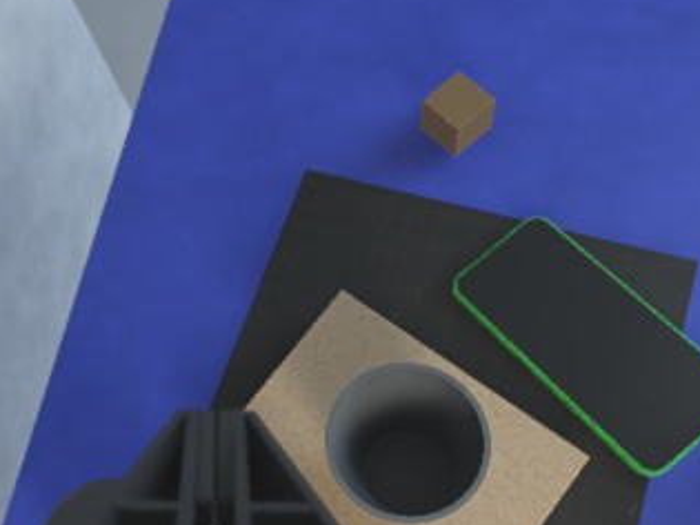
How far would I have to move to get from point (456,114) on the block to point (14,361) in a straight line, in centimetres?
69.1 cm.

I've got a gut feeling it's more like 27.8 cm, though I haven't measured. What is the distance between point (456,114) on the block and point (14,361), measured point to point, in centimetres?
69.1 cm.

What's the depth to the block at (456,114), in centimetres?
53.6 cm.

